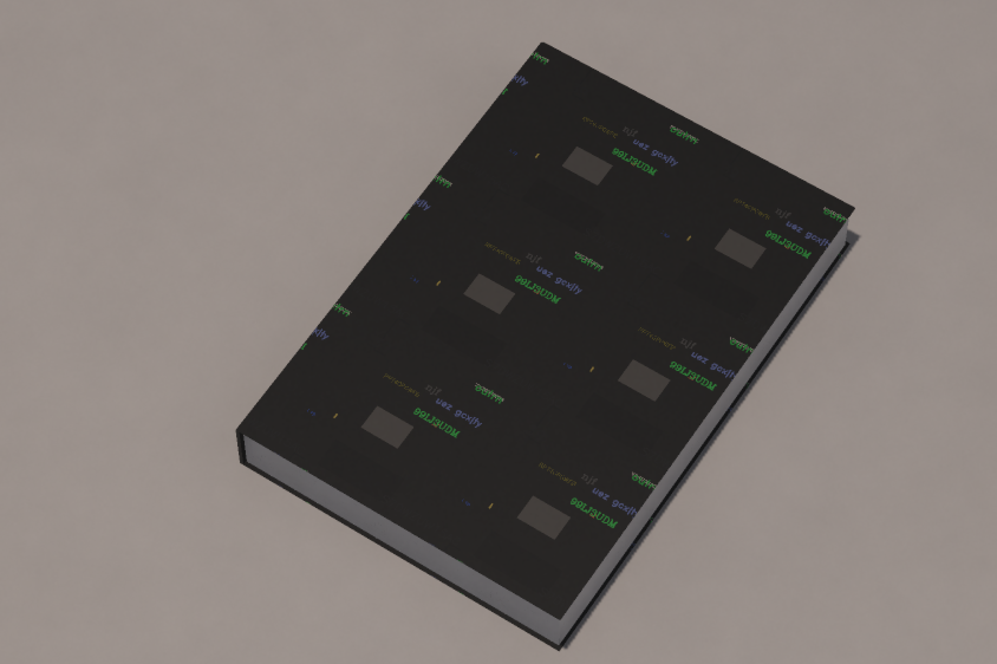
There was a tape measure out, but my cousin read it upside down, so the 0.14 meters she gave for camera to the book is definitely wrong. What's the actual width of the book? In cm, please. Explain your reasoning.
Distance from the camera ≈ 163.7 cm
Edges: (396, 227), (704, 447)
Apparent size = √((704 - 396)² + (447 - 227)²) = 379 px
Focal length ≈ 3620 px
Actual size = distance from the camera · apparent size / focal length = 163.7 · 379 / 3620 = 17.1 cm
